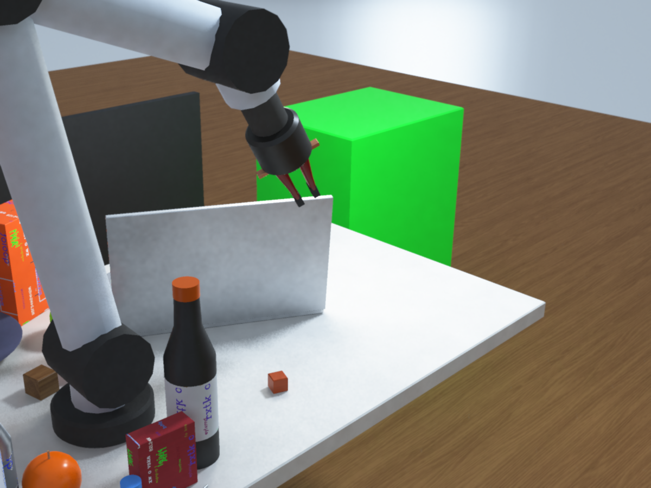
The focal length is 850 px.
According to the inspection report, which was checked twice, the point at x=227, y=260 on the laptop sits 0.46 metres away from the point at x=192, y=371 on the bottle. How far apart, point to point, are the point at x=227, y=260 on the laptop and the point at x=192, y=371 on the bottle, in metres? 0.46
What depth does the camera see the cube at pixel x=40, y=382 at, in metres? 1.531
